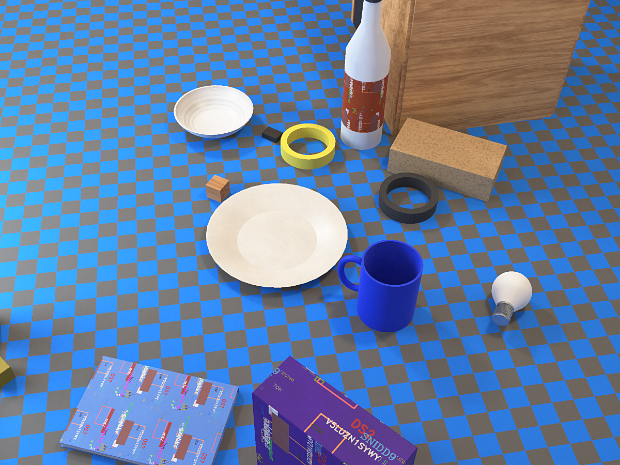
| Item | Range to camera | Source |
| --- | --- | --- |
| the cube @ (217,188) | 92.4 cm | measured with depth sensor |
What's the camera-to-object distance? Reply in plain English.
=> That's given as 92.4 cm.
